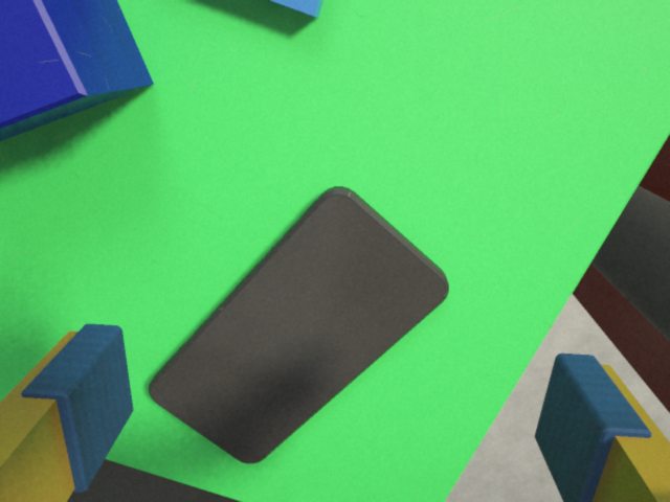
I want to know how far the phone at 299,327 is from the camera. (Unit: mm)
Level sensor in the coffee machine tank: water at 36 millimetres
218 millimetres
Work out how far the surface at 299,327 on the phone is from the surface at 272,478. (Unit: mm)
99 millimetres
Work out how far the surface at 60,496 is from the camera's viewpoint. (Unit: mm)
99 millimetres
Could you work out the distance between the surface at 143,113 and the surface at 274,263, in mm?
78 millimetres
